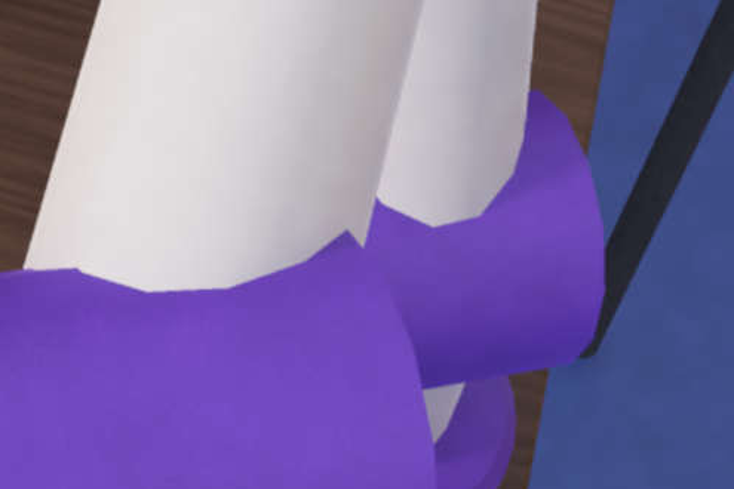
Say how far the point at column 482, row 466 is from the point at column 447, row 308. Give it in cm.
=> 9.1
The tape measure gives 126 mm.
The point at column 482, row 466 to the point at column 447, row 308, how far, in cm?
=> 12.6
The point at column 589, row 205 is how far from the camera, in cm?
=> 87
